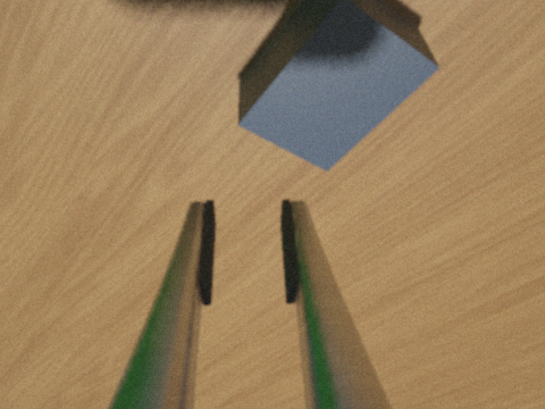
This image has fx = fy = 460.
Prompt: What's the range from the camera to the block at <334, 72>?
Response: 0.155 m from the camera.

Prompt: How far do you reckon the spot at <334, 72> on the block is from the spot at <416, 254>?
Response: It comes to 0.166 m.

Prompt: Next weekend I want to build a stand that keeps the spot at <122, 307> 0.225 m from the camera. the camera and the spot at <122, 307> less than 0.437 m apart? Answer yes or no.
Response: Yes.

